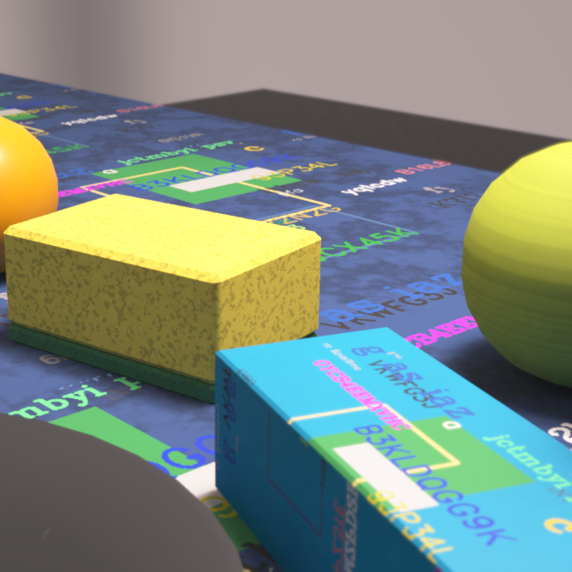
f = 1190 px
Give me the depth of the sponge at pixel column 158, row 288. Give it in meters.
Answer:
It's about 0.346 metres away.
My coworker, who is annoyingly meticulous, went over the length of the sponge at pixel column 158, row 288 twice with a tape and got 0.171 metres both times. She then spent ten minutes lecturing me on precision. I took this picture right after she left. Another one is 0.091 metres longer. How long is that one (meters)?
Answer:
That comes to 0.262 metres.
